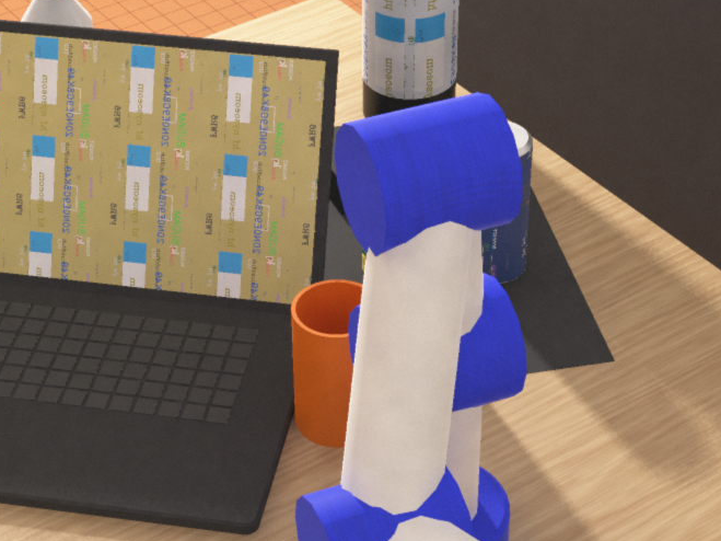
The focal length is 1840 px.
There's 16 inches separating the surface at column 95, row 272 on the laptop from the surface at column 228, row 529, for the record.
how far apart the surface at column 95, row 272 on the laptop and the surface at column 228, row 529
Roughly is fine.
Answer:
No need to estimate: it's 16 inches.
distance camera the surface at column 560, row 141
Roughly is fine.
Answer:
The depth is 108 inches.
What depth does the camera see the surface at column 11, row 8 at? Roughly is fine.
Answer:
Depth: 191 inches.
